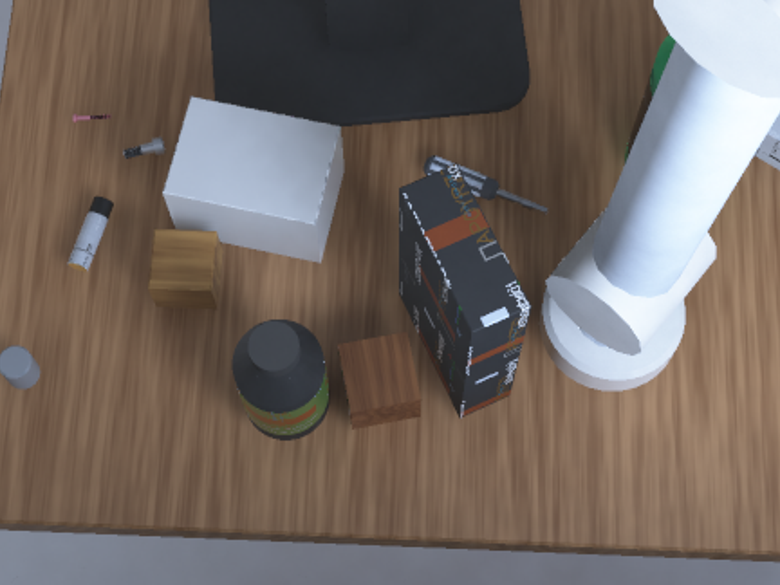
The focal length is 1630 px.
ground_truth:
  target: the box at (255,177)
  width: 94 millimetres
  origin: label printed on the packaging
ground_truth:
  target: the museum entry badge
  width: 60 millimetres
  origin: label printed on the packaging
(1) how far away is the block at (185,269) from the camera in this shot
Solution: The camera is 921 millimetres from the block at (185,269).
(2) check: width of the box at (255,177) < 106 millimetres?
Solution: Yes
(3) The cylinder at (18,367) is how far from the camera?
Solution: 912 millimetres.
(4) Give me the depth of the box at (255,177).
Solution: It's 909 millimetres away.
